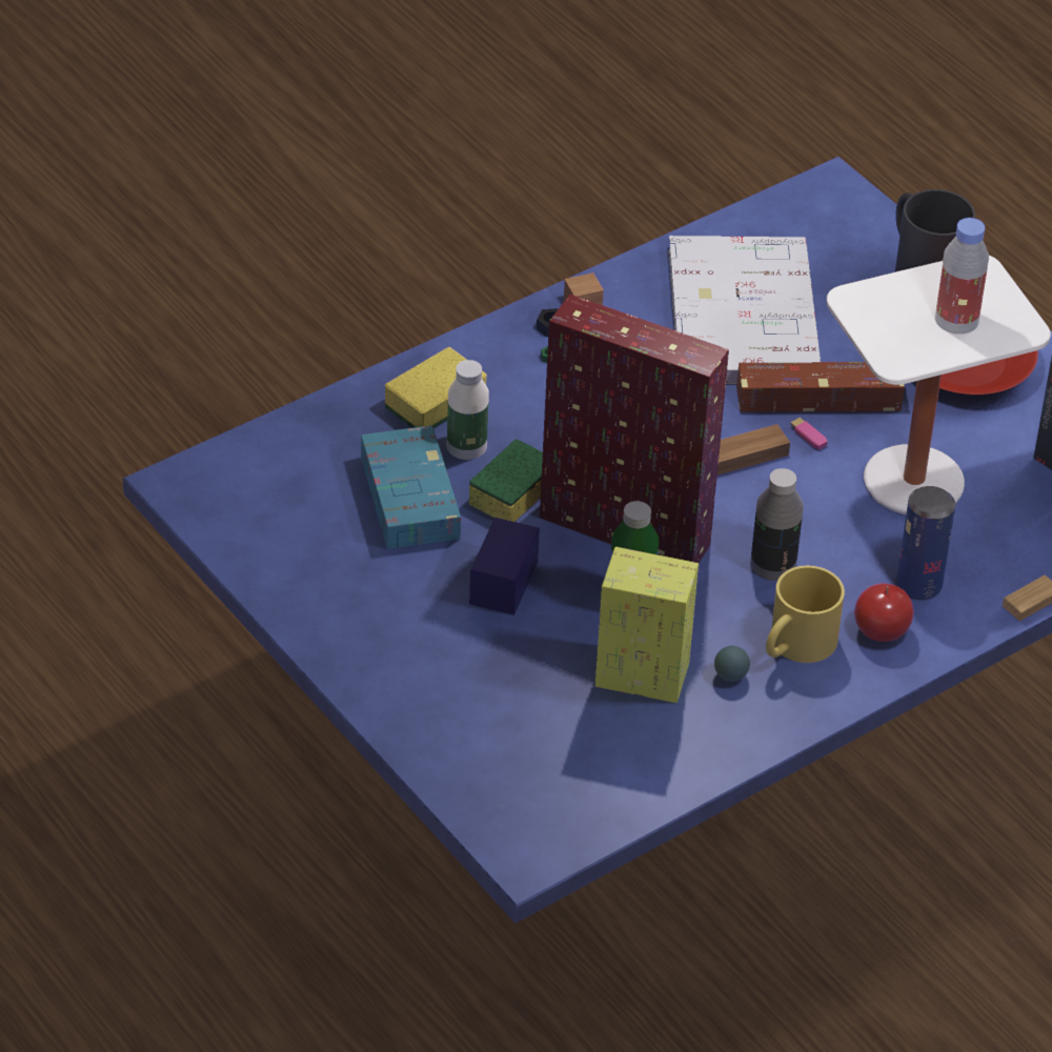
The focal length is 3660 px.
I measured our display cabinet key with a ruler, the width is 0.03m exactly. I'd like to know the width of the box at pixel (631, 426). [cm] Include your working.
Distance ≈ 409.4 cm
Edge pixels: (544, 420), (720, 437)
Size in the image = √((720 - 544)² + (437 - 420)²) = 177 px
Actual size = distance · size in the image / focal length = 409.4 · 177 / 3660 = 19.8 cm
